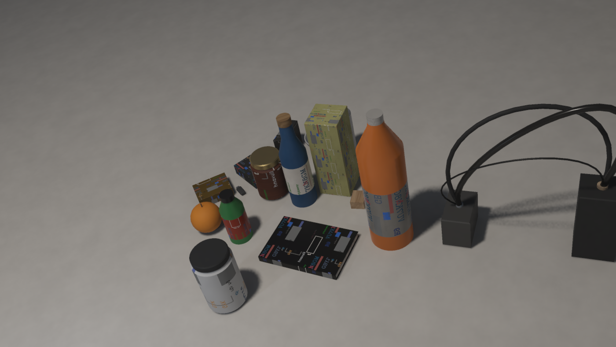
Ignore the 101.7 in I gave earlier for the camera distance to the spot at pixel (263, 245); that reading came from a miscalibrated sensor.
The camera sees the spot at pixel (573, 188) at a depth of 51.3 in.
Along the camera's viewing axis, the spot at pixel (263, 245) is 53.1 in out.
